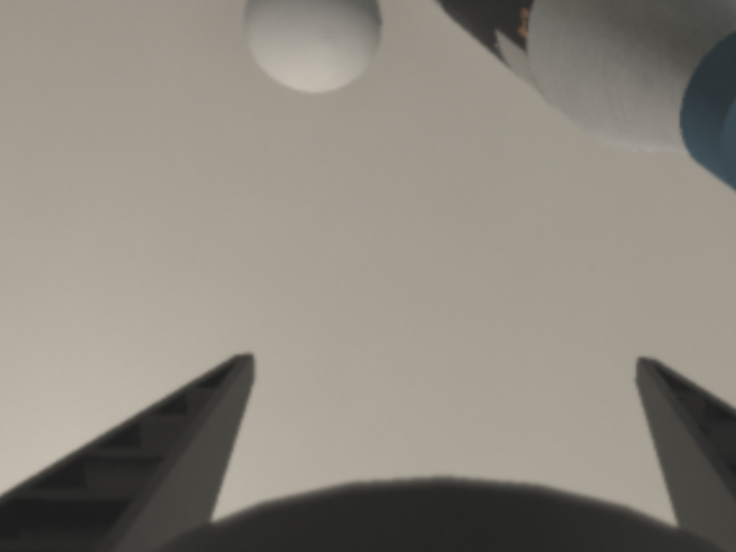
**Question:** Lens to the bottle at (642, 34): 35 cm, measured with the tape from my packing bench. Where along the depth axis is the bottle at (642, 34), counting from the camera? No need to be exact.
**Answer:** That's 35 cm.

